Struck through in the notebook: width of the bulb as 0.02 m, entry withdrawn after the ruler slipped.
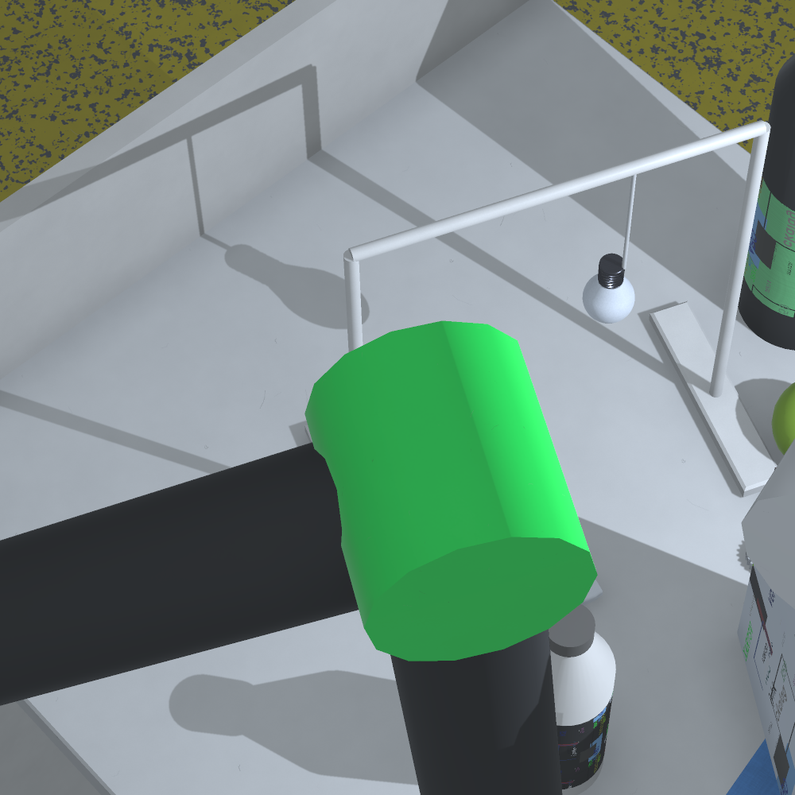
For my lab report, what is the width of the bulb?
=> 0.03 m
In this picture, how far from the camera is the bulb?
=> 1.53 m
